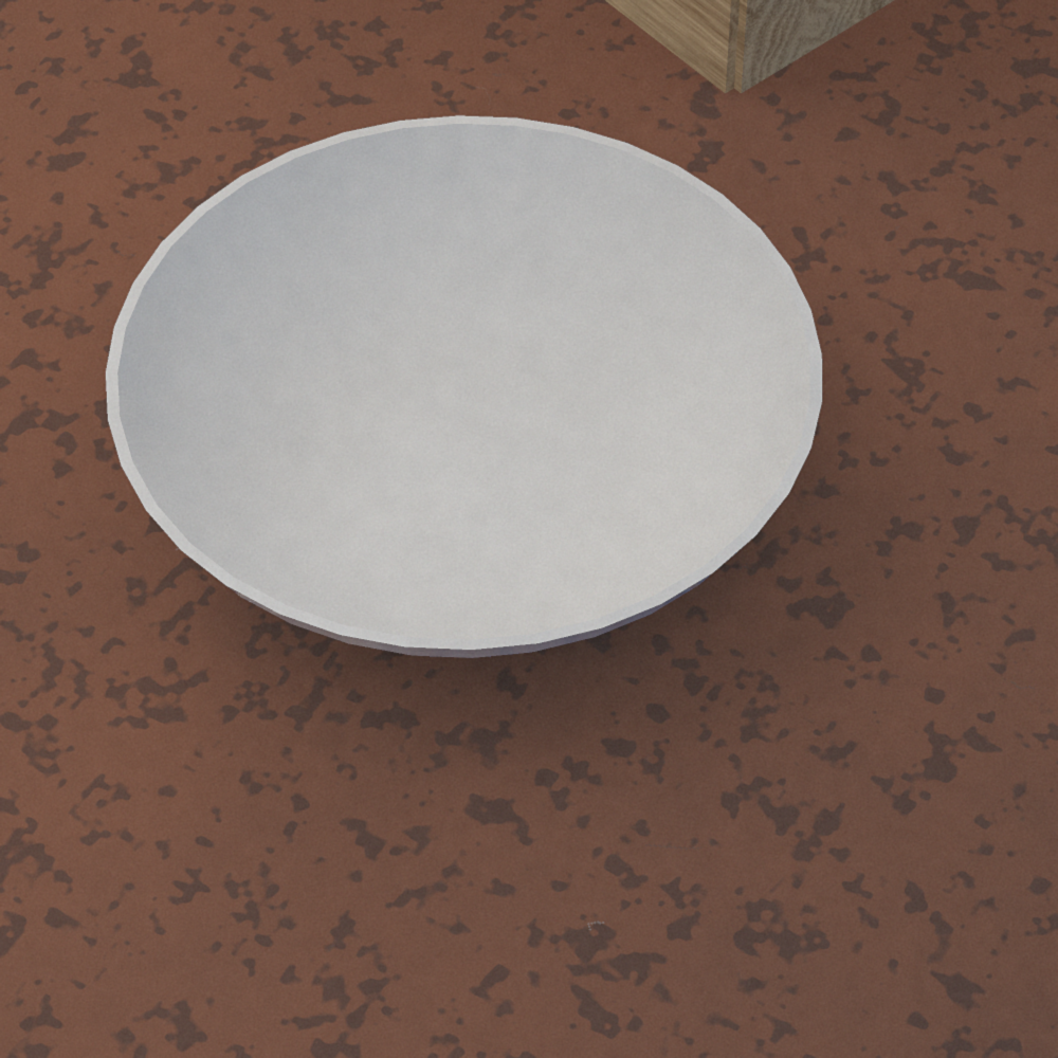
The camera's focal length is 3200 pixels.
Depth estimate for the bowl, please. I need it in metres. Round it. 0.86 m.
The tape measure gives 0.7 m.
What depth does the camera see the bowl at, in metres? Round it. 0.7 m.
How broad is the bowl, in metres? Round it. 0.15 m.
